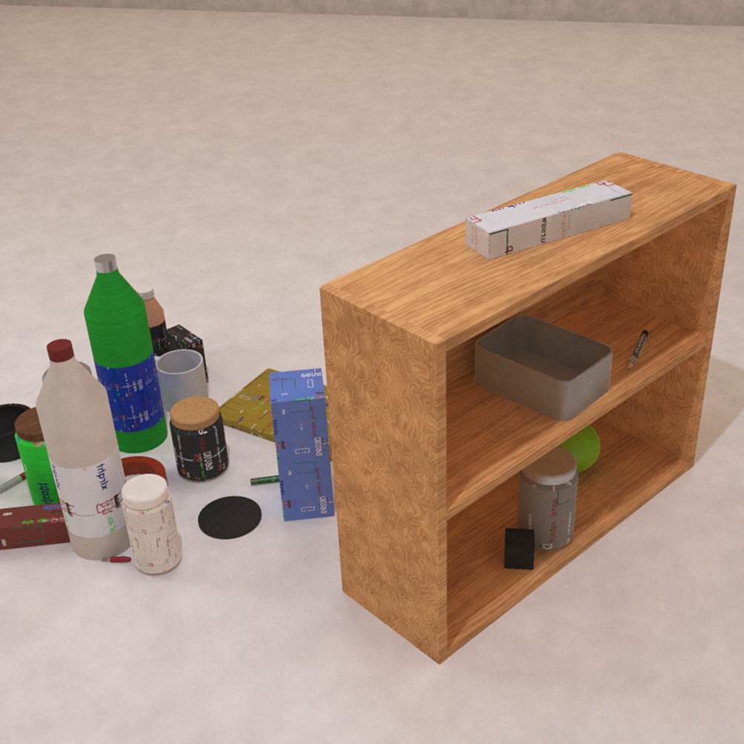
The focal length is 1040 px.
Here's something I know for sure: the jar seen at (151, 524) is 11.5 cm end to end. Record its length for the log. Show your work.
Real size = 11.5 cm (given)
So the length is 11.5 cm.
